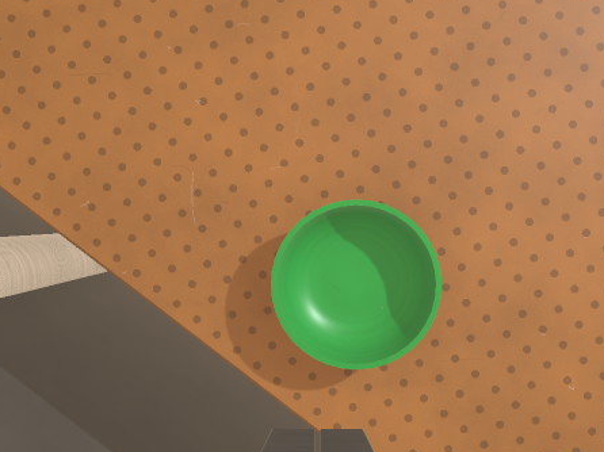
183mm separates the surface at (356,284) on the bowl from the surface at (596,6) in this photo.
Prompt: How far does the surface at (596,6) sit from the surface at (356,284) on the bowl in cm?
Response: 18.3 cm.

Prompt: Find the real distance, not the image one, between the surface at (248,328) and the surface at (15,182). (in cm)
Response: 14.1 cm.

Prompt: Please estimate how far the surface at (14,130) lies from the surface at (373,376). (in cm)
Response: 22.2 cm.

